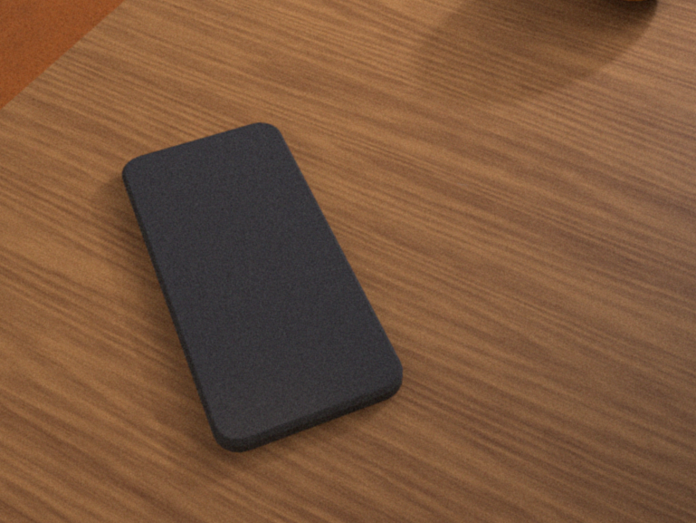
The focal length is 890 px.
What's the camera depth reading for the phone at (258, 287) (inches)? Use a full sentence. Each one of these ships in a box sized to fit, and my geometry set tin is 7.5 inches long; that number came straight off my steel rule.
The camera is separated from the phone at (258, 287) by 13.8 inches.
